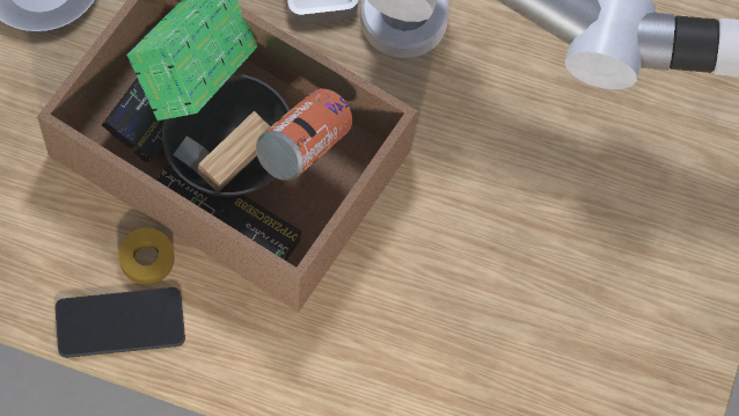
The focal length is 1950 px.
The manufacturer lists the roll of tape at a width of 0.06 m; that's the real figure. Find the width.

You said it's 0.06 m.

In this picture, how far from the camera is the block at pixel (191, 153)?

The camera is 2.12 m from the block at pixel (191, 153).

